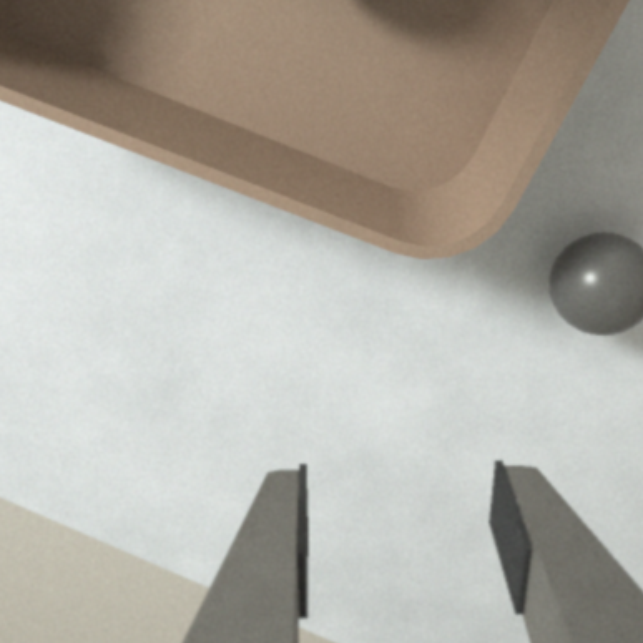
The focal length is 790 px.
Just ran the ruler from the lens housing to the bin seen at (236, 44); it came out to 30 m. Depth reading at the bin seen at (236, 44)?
That 30 m doesn't fit this picture. I'd estimate 29.9 cm.
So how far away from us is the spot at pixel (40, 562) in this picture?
135.1 cm
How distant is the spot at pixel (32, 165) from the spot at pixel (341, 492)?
21.7 cm
